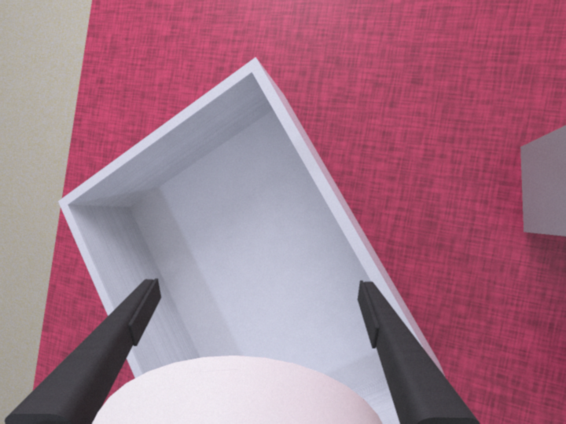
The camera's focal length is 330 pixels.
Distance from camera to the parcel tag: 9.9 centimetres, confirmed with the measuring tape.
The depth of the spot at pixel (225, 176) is 30.8 centimetres.
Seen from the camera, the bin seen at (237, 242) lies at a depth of 30.4 centimetres.
